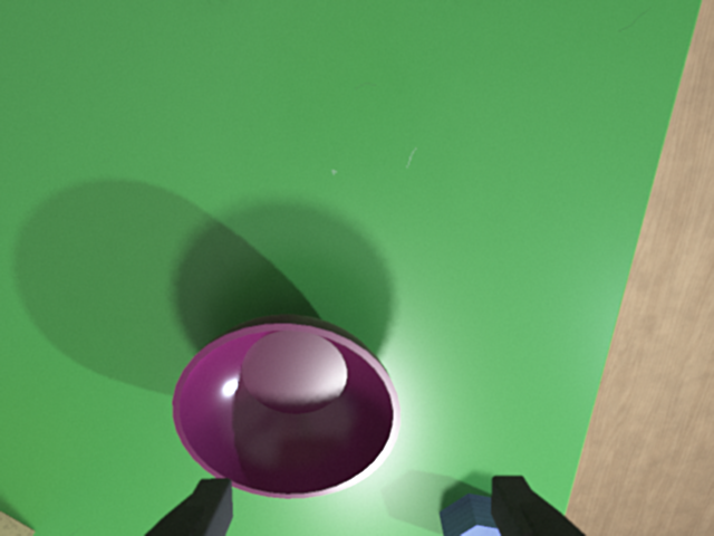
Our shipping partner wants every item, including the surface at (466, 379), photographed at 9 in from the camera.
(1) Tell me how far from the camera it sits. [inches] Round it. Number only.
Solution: 10
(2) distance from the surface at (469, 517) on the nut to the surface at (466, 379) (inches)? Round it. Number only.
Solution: 3
